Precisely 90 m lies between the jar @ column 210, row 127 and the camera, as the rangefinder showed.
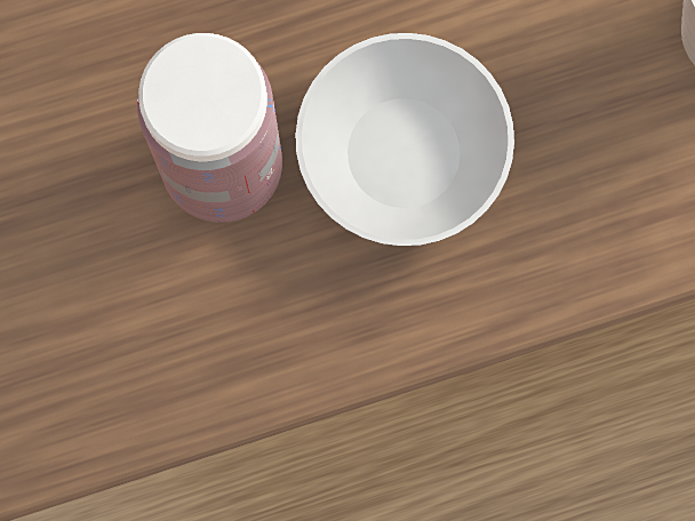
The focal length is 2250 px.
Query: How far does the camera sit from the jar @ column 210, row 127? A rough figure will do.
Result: That 90 m doesn't fit this picture. I'd estimate 1 m.
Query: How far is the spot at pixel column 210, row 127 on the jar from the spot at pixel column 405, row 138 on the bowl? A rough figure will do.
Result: about 0.17 m
